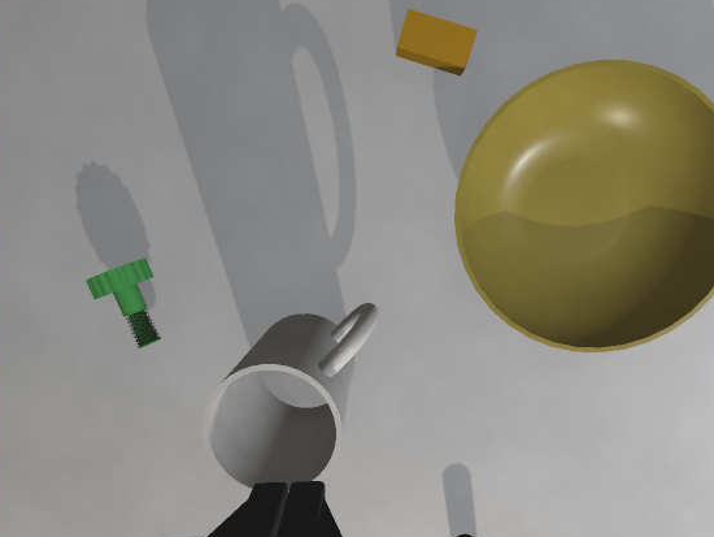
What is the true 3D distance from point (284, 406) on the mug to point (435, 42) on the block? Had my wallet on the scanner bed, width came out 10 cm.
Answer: 25 cm.
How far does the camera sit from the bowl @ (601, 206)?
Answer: 35.3 cm.
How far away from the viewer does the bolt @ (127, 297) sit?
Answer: 35.4 cm.
